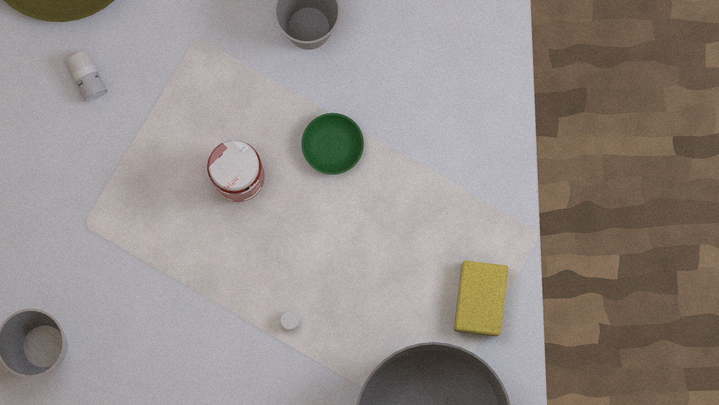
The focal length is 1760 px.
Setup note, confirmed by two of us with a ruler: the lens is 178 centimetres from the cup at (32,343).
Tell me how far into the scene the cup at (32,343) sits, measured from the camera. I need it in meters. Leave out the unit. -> 1.78
